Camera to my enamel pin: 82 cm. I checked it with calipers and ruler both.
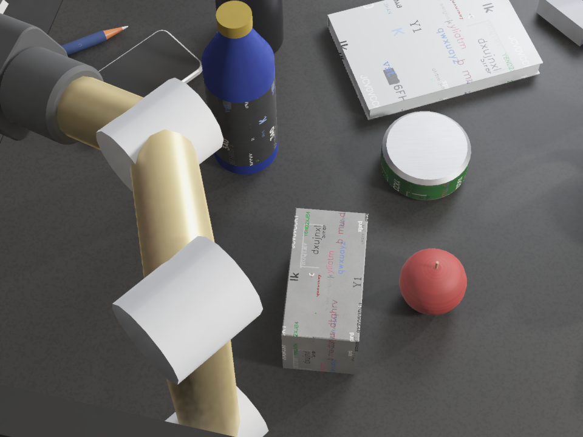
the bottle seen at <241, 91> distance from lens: 92.8 cm
